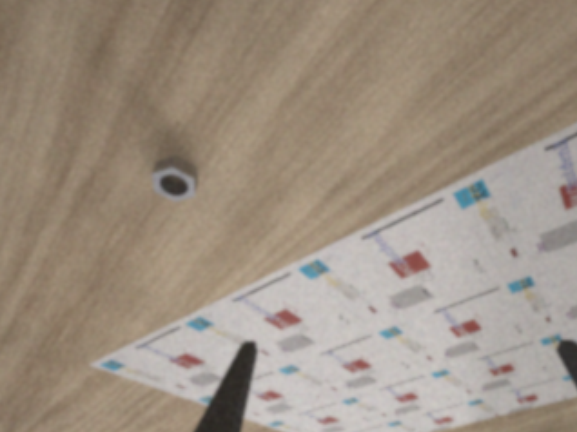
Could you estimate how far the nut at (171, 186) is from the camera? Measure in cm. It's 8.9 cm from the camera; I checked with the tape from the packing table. 8.9 cm
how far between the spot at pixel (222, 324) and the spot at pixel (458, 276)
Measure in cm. about 7.4 cm
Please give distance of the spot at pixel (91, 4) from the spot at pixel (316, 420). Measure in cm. about 18.8 cm
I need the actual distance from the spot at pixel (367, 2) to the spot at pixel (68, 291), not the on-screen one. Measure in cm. about 10.4 cm
